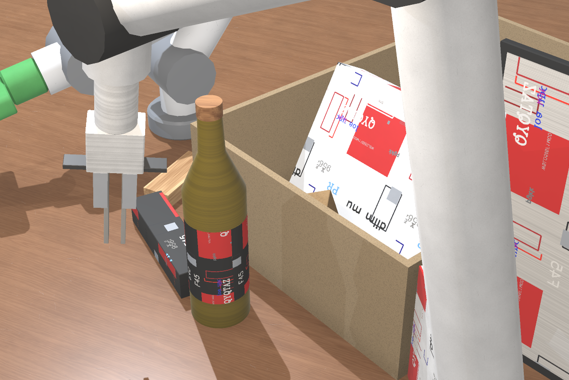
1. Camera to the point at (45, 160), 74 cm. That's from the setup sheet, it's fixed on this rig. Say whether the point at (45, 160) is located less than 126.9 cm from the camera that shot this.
Yes
